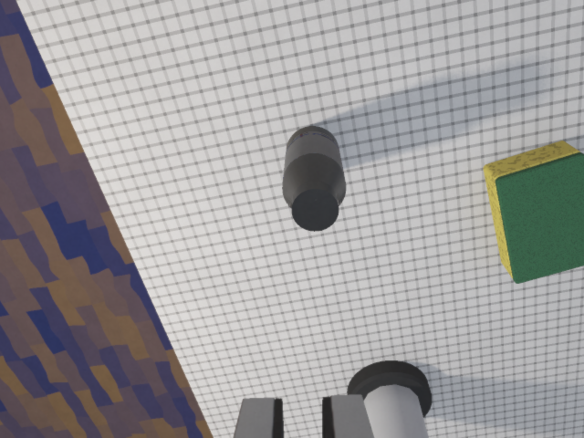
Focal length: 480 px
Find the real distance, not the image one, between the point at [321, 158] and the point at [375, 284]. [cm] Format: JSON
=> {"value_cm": 18.1}
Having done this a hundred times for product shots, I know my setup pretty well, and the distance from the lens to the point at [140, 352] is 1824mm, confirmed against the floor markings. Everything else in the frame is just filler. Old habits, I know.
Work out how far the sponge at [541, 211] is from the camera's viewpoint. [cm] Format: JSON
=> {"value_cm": 40.1}
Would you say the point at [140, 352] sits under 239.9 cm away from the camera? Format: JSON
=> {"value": true}
